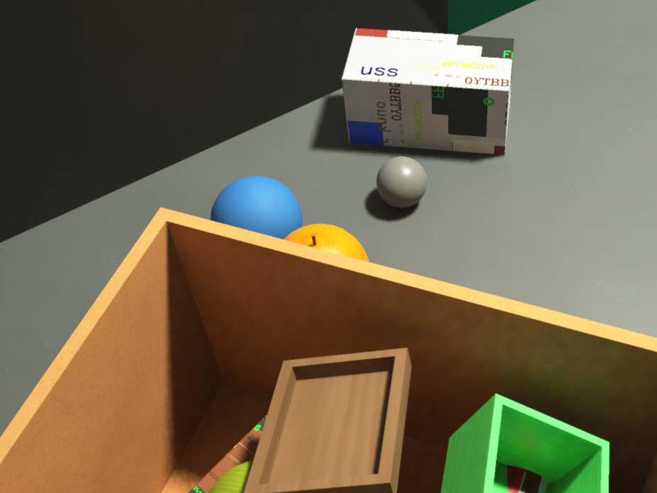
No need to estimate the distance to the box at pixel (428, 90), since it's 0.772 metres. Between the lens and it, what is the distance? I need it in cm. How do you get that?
Distance from the camera ≈ 77.2 cm (from the question)
So the depth is 77.2 cm.
